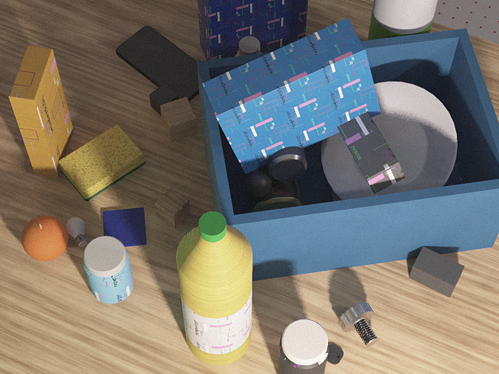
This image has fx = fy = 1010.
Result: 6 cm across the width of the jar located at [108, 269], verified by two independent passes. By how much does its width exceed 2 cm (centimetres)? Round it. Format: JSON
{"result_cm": 4}
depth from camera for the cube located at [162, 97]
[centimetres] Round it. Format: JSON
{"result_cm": 156}
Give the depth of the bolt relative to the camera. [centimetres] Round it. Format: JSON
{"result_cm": 137}
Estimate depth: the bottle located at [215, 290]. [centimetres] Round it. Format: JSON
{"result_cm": 117}
